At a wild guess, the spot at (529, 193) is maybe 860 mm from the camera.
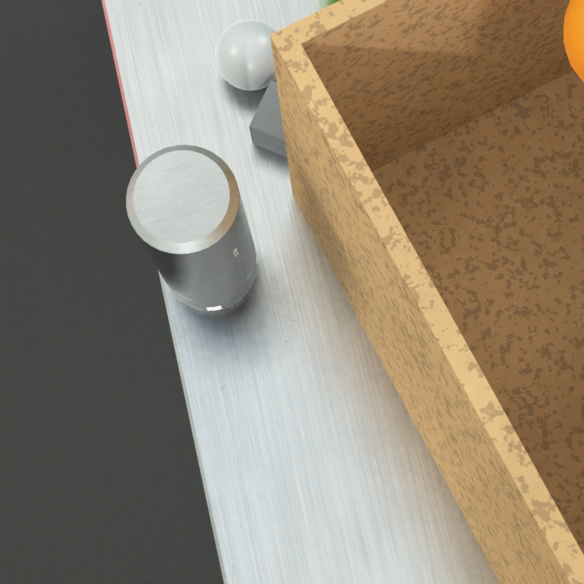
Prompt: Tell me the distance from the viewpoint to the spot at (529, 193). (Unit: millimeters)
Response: 731 mm

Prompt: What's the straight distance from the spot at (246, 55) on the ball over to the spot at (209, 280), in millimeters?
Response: 141 mm

